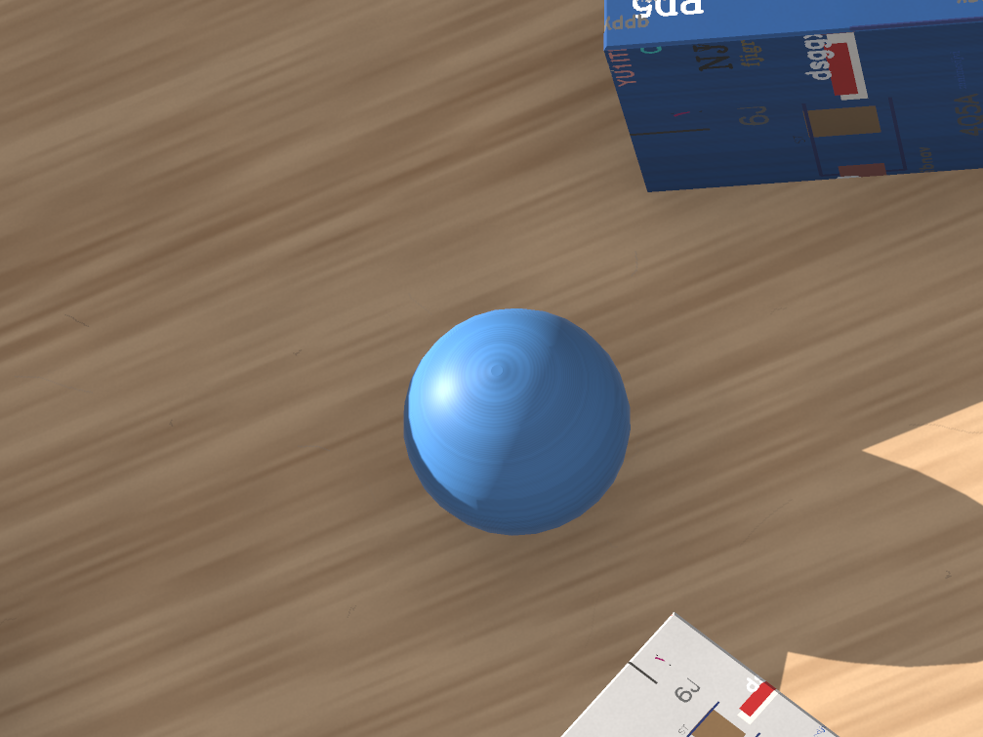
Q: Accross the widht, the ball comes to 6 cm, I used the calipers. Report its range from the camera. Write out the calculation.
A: Physical size = 6.0 cm (given)
Edges: (415, 472), (618, 371)
Size in the image = sqrt((618 - 415)^2 + (472 - 371)^2) = 227 px
Focal length: about 5070 px
Distance = focal length * physical size / size in the image = 5070 * 6.0 / 227 = 134.0 cm
